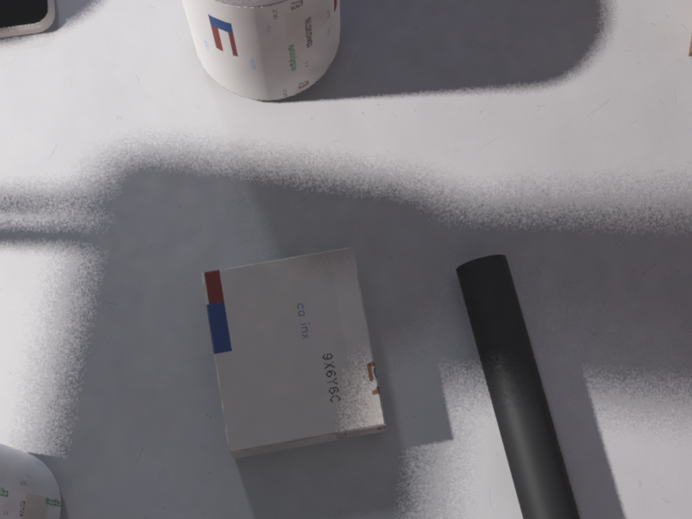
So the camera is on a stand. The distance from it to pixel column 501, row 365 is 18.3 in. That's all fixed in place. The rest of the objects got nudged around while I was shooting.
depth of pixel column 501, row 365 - 18.3 in
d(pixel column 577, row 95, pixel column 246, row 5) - 6.6 in
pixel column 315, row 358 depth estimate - 18.2 in
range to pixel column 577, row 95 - 20.3 in
